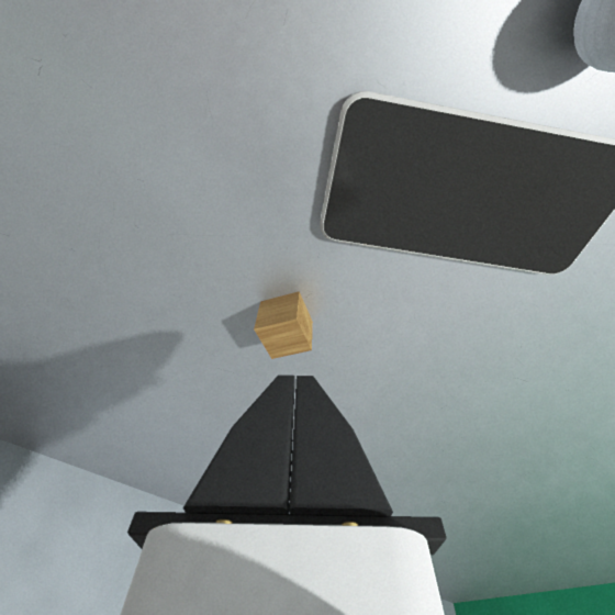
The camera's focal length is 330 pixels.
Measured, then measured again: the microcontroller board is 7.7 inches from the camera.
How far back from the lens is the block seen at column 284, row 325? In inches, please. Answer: The camera is 8.1 inches from the block seen at column 284, row 325.
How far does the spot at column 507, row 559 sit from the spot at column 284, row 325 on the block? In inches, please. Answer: Roughly 26.7 inches.
